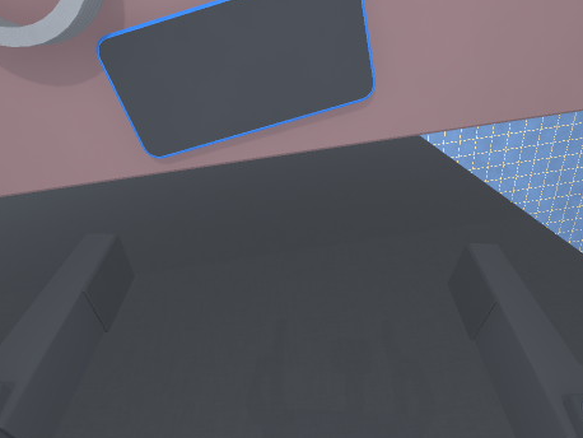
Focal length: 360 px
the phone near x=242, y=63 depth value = 0.214 metres
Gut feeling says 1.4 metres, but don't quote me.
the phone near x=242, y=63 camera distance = 0.214 metres
